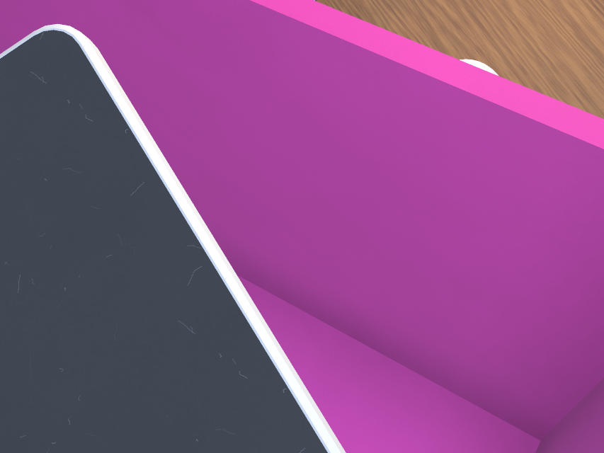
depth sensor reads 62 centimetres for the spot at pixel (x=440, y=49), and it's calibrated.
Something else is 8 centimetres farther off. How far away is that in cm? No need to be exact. Going by the figure you gave, it's 70 centimetres.
